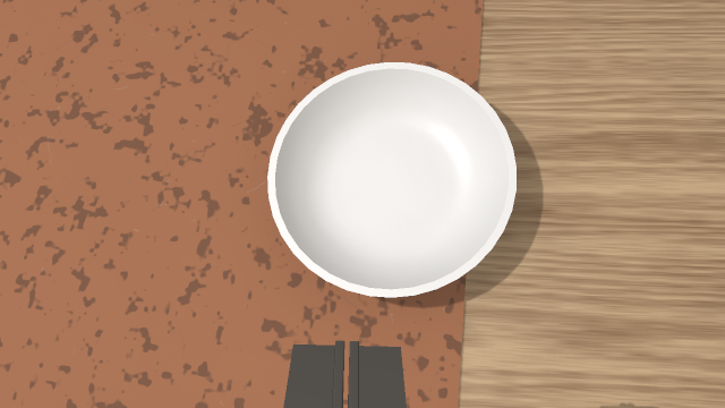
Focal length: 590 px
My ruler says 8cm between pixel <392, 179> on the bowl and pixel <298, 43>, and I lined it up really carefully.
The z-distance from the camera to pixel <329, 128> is 25cm.
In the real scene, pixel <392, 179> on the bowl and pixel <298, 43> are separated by 8cm, point to point.
